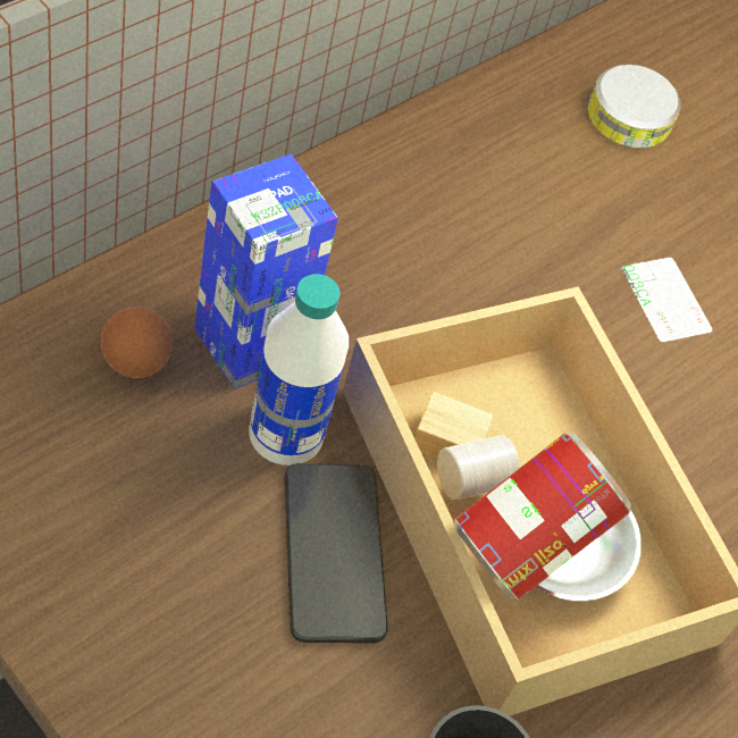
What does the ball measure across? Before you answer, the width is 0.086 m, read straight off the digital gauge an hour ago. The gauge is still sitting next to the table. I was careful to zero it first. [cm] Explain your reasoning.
Actual size: about 8.6 cm (from the question)
Answer: 8.6 cm
